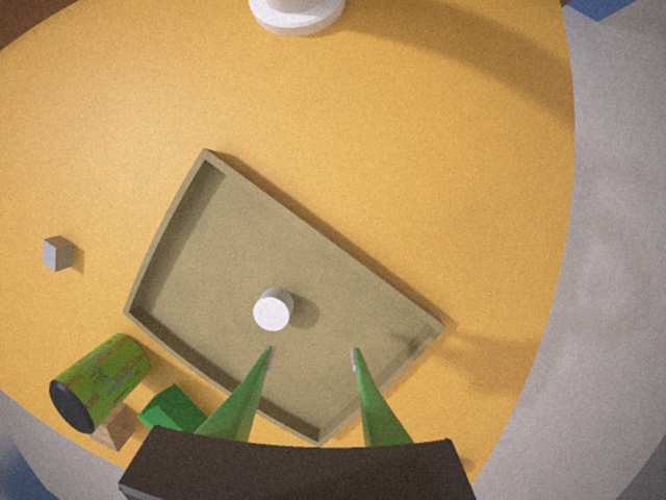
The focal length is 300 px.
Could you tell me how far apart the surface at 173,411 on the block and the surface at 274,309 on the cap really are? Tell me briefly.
Estimated: 187 mm.
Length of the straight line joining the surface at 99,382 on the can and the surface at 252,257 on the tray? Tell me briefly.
Estimated: 206 mm.
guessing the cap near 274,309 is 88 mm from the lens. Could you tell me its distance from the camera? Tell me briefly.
Approximately 243 mm.
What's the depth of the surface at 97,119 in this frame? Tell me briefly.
The camera is 240 mm from the surface at 97,119.
